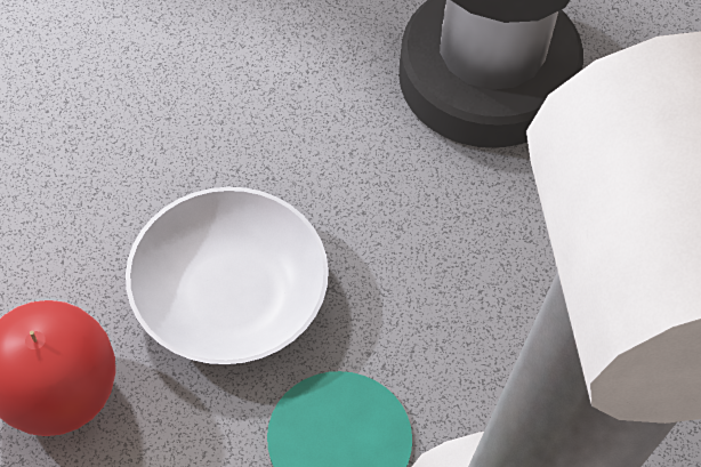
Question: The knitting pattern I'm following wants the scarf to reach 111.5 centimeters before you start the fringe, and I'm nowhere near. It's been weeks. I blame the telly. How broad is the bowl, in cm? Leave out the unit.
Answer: 13.1

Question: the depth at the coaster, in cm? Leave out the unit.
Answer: 76.9

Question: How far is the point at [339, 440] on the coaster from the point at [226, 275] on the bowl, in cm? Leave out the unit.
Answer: 13.9

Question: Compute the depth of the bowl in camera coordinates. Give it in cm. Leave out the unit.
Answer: 82.4

